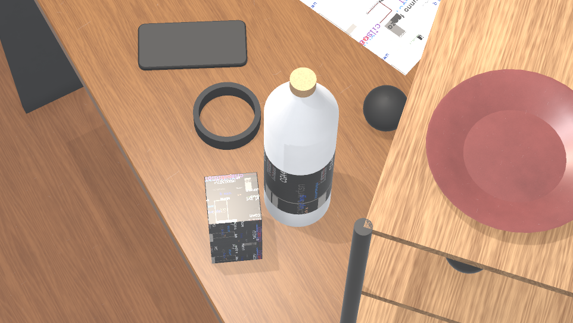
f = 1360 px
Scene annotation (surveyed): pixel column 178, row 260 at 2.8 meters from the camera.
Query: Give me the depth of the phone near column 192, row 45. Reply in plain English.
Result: That's 1.95 meters.
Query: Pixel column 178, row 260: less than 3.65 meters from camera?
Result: Yes.
